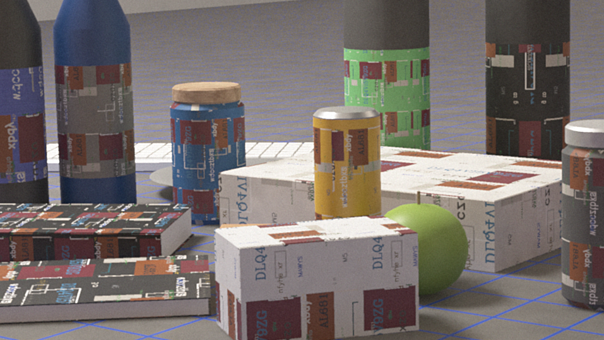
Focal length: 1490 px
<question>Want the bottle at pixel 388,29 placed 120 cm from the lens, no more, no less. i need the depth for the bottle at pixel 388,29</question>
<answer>Depth: 148.3 cm.</answer>
